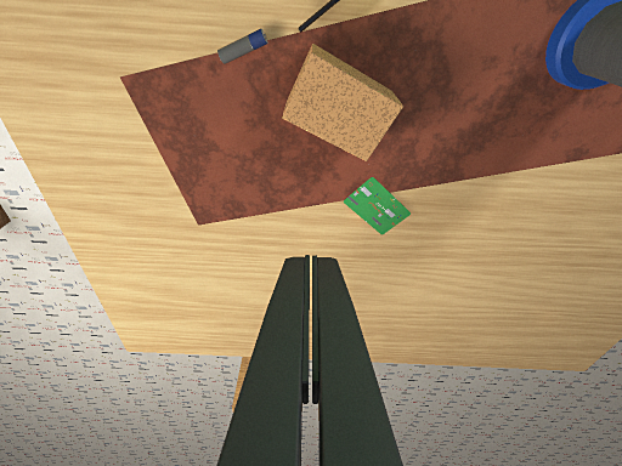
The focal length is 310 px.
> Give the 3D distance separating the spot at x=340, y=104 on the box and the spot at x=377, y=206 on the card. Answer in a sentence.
I'd say 177 mm.
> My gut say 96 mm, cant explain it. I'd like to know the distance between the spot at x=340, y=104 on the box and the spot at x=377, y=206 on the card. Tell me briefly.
Looks like 177 mm.
